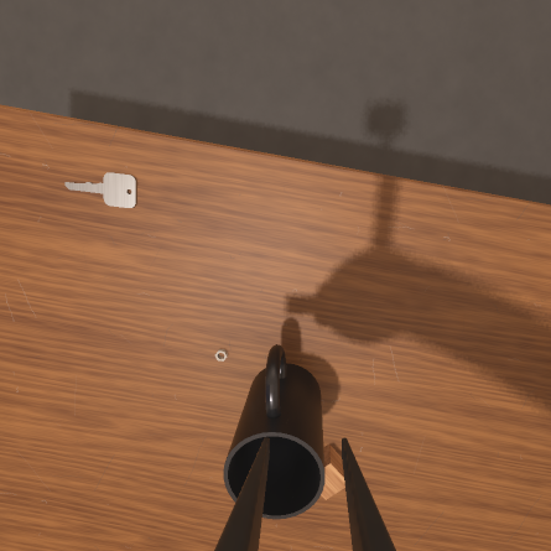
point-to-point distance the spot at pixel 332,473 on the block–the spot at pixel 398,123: 81.4 cm
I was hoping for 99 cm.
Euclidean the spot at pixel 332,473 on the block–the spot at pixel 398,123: 81.4 cm
